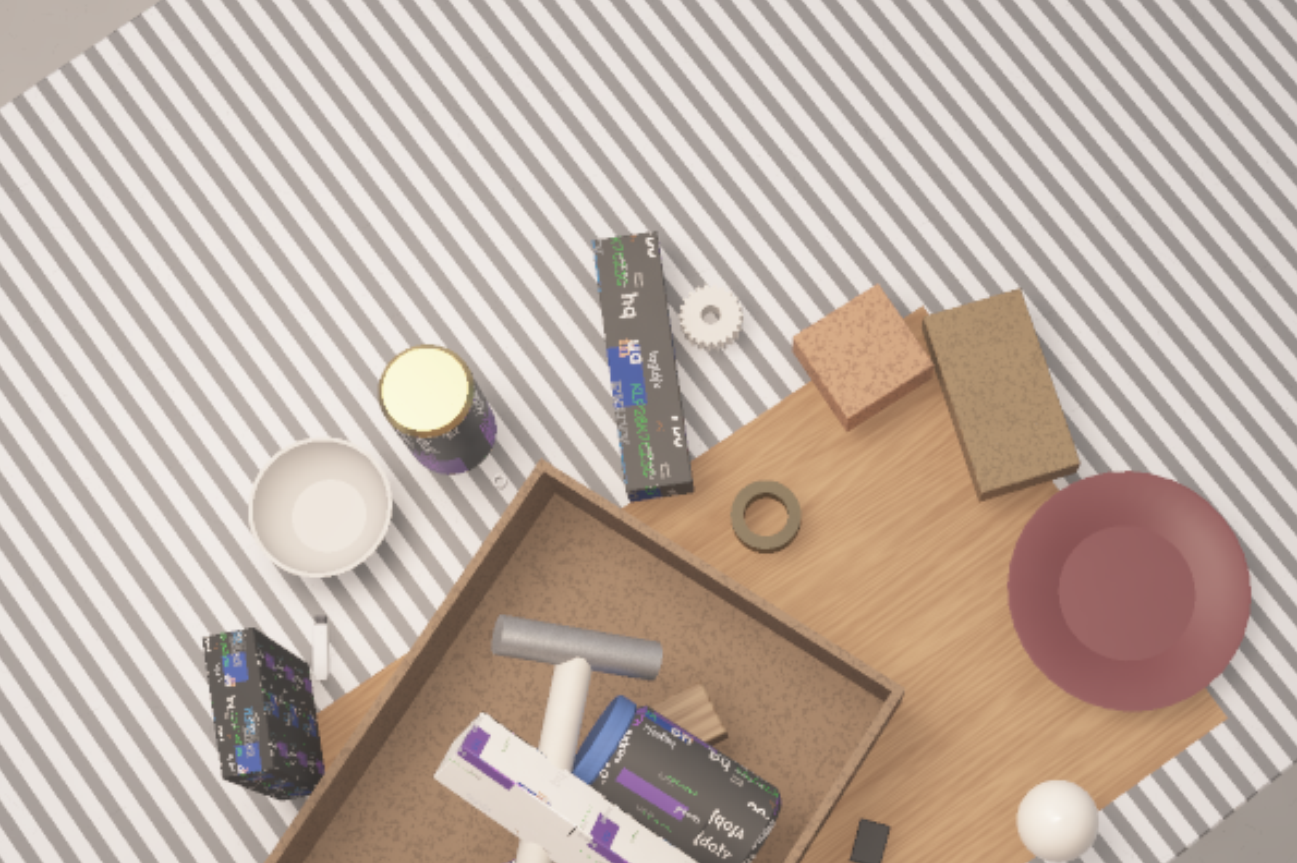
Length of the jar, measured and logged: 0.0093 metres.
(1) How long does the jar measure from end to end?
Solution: Roughly 0.14 metres. The 0.0093 metres figure must have the wrong number or unit.
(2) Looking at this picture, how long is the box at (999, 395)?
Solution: ~0.14 metres.
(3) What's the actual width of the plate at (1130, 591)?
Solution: ~0.17 metres.
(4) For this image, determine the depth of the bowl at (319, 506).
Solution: ~1.68 metres.
